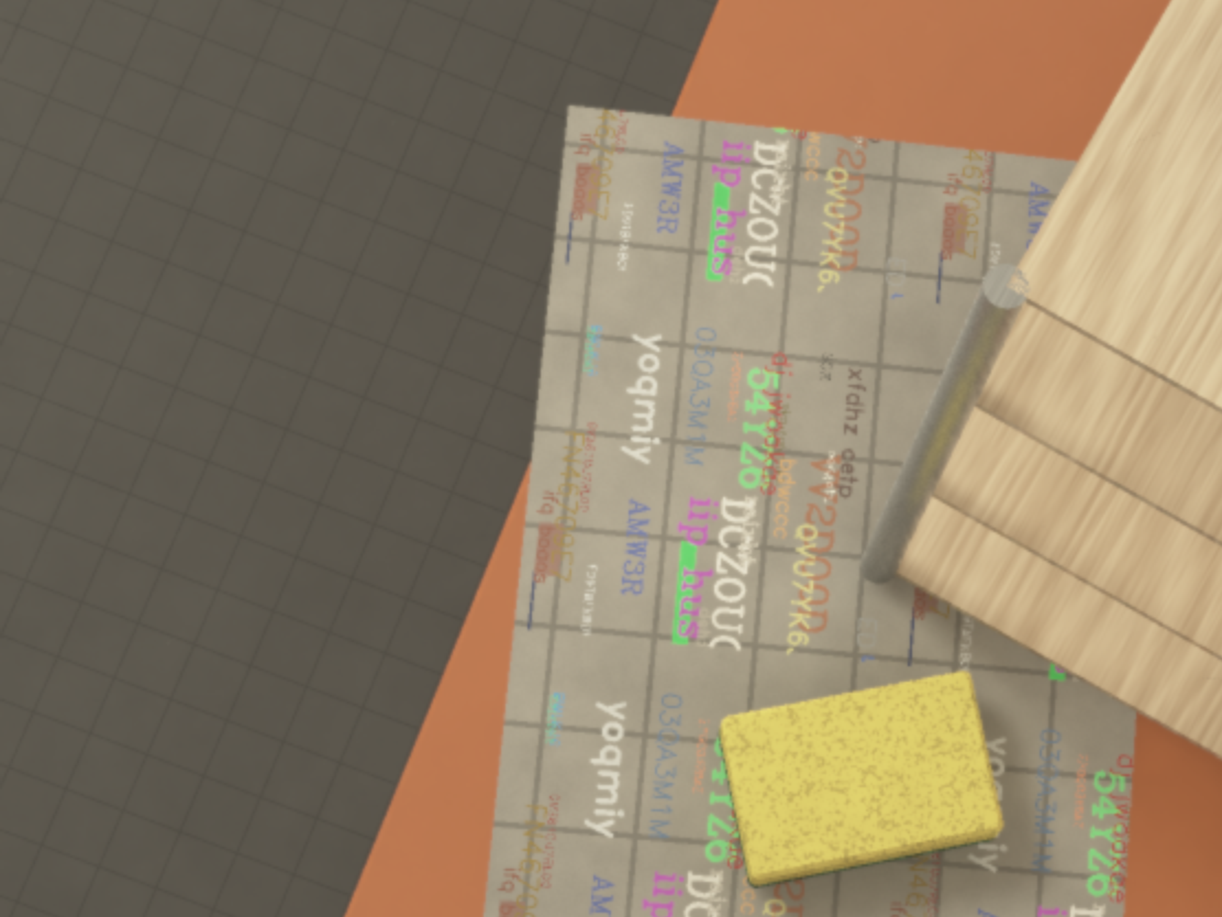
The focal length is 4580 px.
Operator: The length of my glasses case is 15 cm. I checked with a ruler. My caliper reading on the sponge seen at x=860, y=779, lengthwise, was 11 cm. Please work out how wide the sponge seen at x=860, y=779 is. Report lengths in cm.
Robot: 7 cm
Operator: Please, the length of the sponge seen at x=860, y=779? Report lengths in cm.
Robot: 11 cm
